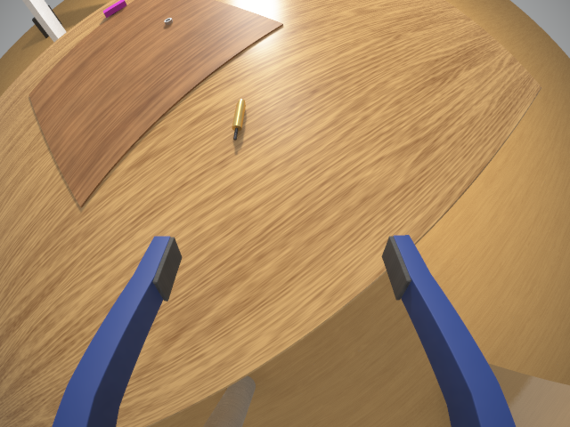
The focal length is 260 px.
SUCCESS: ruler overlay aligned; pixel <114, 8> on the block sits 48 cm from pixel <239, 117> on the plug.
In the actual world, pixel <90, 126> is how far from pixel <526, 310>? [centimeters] About 167.2 cm
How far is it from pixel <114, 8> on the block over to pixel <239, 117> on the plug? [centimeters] 48 cm
